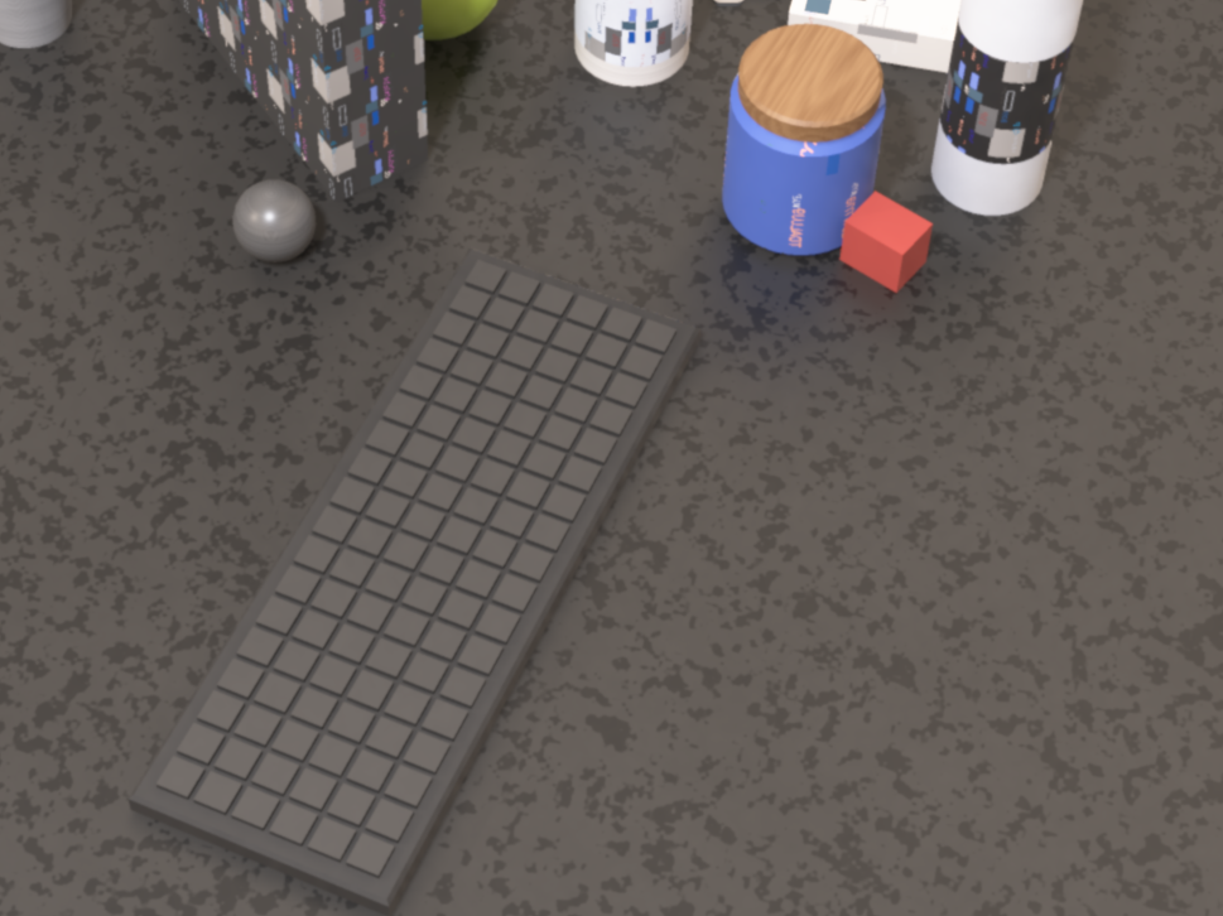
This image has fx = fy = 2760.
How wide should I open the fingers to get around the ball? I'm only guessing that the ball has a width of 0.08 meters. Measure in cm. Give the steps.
Distance ~ 141.6 cm
Edge pixels: (234, 220), (314, 220)
Apparent size = 314 - 234 = 80 px
Real size = distance * apparent size / focal length = 141.6 * 80 / 2760 = 4.1 cm
